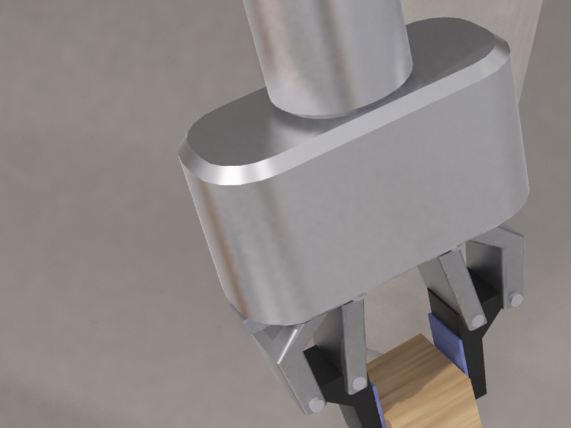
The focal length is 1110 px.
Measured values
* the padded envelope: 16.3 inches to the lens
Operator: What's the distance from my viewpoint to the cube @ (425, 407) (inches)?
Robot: 14 inches
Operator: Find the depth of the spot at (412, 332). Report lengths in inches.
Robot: 63.7 inches
